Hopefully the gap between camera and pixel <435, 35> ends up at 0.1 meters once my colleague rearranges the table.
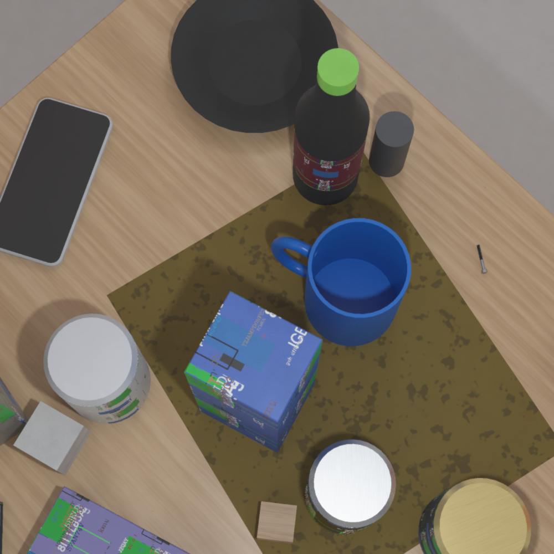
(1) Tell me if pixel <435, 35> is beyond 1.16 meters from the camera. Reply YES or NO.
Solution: YES
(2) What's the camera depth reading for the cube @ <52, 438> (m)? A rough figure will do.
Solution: about 0.99 meters
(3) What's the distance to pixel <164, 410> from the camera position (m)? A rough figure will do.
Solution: about 1.04 meters
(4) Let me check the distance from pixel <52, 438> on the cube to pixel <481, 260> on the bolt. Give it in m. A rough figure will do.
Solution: about 0.4 meters
